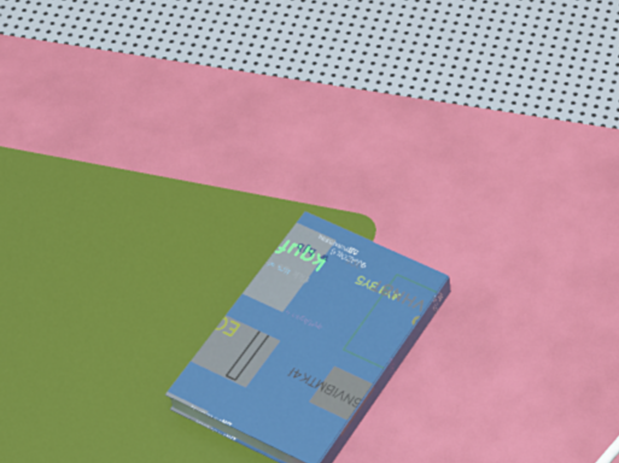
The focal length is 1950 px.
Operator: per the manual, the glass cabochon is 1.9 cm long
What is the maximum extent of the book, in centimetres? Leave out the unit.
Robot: 18
